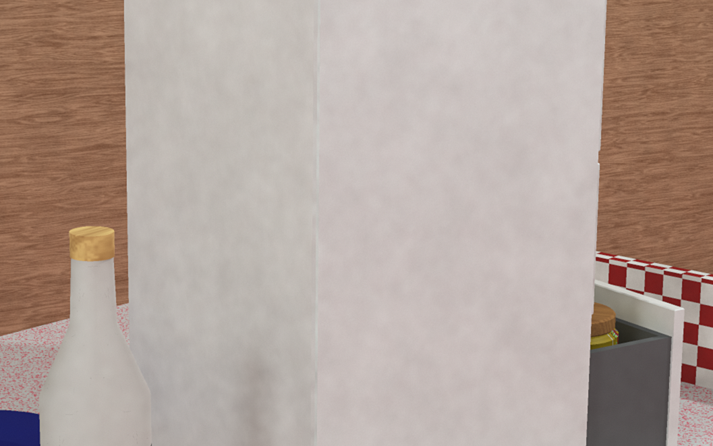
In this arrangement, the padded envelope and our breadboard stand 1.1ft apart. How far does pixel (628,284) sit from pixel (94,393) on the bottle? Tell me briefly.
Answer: Straight line: 2.8ft.
